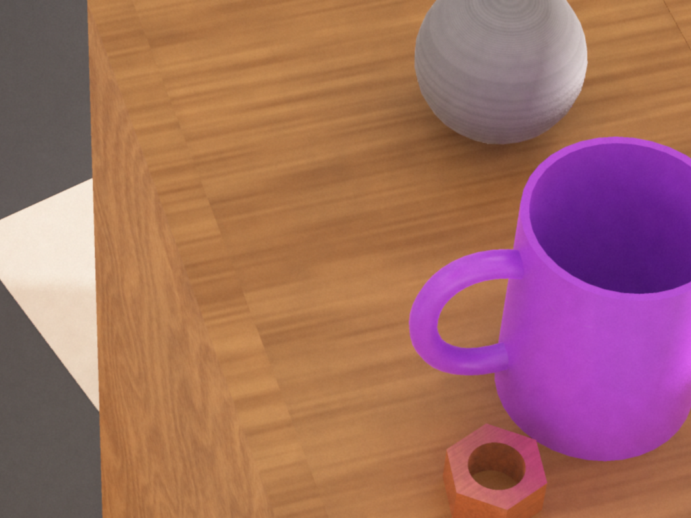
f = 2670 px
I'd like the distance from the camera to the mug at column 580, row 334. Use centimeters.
90.1

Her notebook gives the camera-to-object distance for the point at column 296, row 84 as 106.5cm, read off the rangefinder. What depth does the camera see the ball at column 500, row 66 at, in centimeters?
100.1

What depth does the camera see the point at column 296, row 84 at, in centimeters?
106.5

